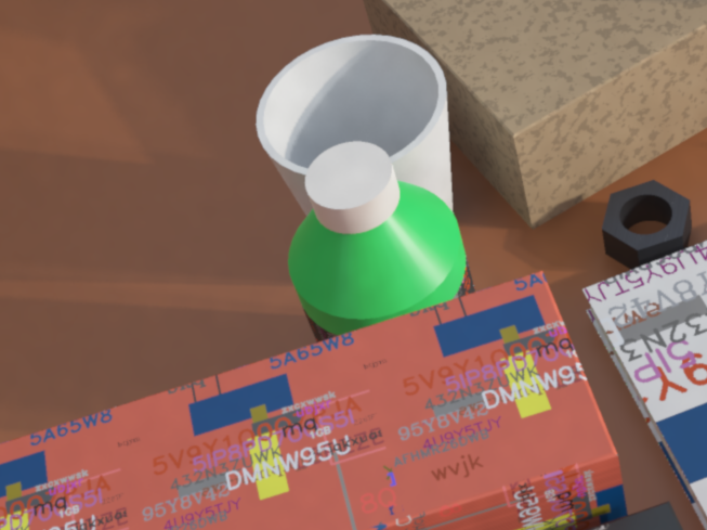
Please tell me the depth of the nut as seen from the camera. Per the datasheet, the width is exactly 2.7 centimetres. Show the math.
Real size = 2.7 cm (from the question)
Endpoints: (603, 237), (689, 208)
Apparent size = √((689 − 603)² + (237 − 208)²) = 91 px
Focal length ≈ 1510 px
Distance = focal length × real size / apparent size = 1510 × 2.7 / 91 = 44.8 cm
